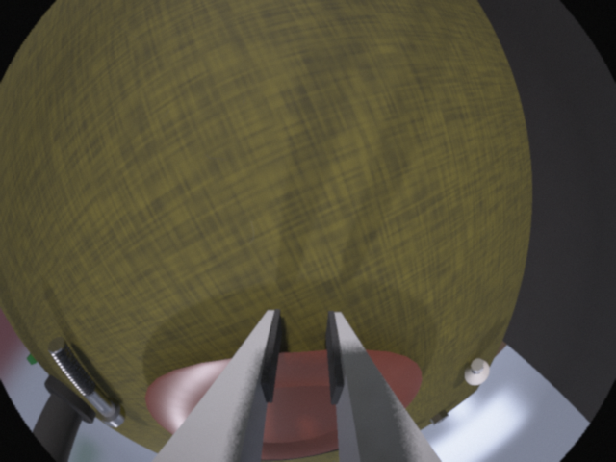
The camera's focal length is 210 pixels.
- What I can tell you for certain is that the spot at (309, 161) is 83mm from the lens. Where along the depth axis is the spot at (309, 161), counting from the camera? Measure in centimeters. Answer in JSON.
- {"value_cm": 8.3}
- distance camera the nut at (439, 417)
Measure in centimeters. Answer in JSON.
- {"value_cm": 24.9}
